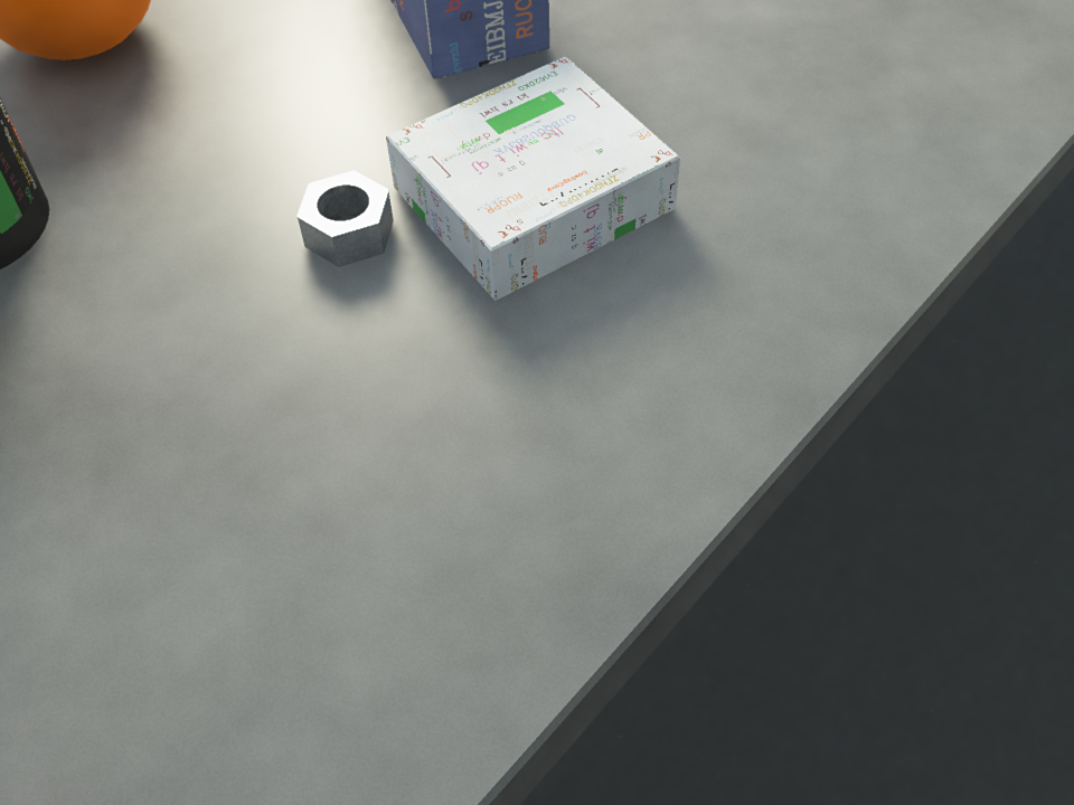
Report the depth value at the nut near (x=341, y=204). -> approx. 19.2 inches
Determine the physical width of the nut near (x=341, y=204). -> approx. 1.4 inches
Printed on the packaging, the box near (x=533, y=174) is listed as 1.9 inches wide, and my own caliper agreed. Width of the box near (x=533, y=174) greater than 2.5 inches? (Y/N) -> N
